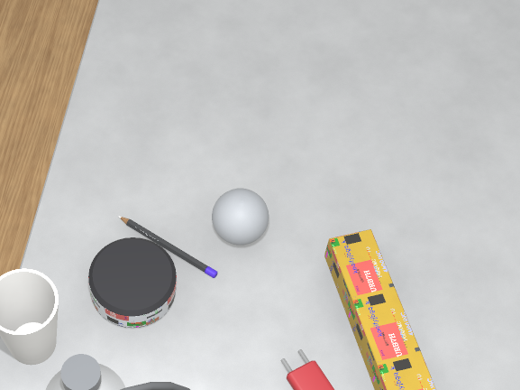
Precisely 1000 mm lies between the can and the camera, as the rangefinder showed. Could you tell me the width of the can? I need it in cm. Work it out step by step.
Depth = 100.0 cm, as given
Edge pixels: (89, 282), (176, 282)
Apparent size = 176 - 89 = 87 px
Focal length ≈ 1070 px
True size = depth · apparent size / focal length = 100.0 · 87 / 1070 = 8.1 cm
